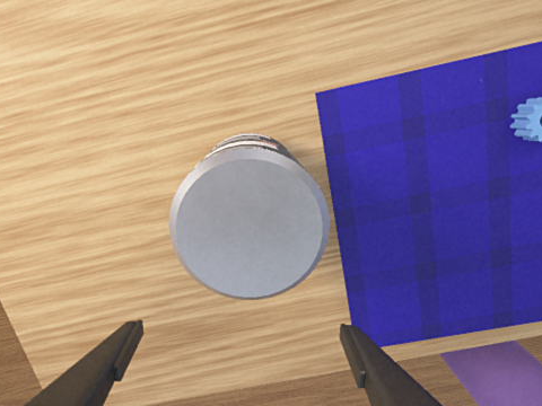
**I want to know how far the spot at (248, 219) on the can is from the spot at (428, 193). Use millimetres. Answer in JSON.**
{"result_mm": 173}

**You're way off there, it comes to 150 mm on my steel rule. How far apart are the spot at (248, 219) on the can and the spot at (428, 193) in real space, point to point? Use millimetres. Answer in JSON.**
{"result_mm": 150}

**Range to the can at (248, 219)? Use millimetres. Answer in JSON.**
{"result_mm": 132}

